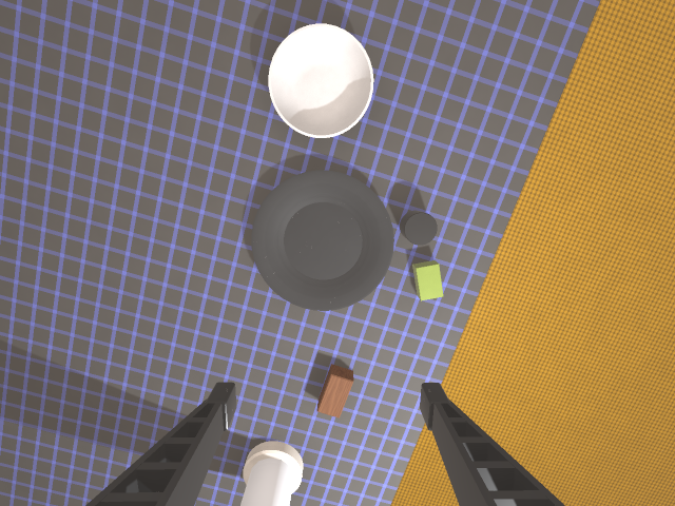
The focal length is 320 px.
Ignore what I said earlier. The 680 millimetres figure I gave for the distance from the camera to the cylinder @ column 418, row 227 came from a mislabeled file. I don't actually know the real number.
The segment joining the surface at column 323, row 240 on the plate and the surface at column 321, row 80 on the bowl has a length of 196 millimetres.
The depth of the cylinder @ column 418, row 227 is 397 millimetres.
